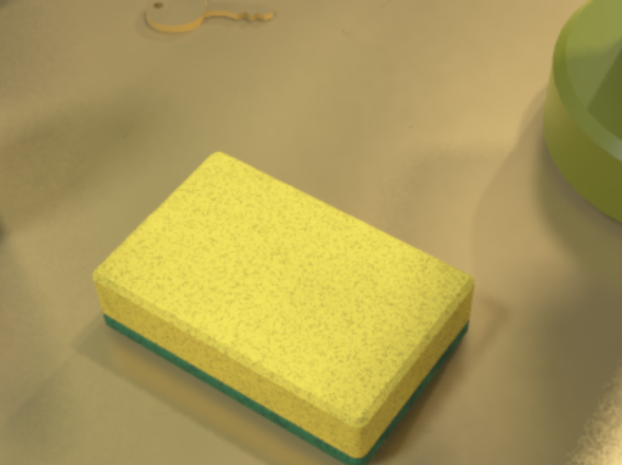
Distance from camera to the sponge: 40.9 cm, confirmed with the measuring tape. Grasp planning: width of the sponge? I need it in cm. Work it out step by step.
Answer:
Depth ≈ 40.9 cm (from the question)
Edges: (226, 393), (334, 209)
Size in pixels = sqrt((334 - 226)^2 + (393 - 209)^2) = 213 px
Focal length ≈ 1200 px
True size = depth * size in pixels / focal length = 40.9 * 213 / 1200 = 7.3 cm
